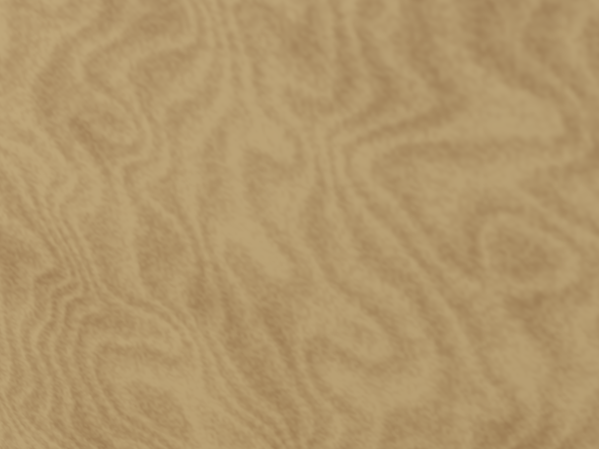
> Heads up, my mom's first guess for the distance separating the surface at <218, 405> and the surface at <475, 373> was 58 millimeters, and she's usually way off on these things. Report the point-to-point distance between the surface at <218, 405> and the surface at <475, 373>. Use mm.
75 millimeters
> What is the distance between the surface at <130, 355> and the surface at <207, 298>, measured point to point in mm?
39 millimeters
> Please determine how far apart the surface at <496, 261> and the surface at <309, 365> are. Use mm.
63 millimeters
